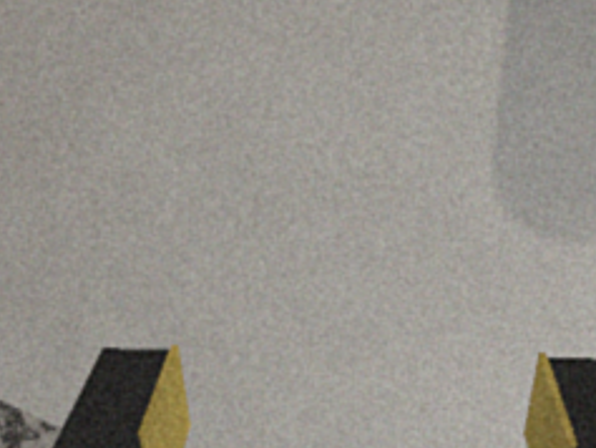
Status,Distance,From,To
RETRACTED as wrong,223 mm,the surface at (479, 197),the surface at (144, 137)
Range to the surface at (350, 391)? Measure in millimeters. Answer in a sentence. Along the camera's viewing axis, the surface at (350, 391) is 396 mm out.
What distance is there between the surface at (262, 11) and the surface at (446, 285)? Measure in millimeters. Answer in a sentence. The segment joining the surface at (262, 11) and the surface at (446, 285) has a length of 189 mm.
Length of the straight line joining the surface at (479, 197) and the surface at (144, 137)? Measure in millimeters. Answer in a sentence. The distance from the surface at (479, 197) to the surface at (144, 137) is 206 mm.
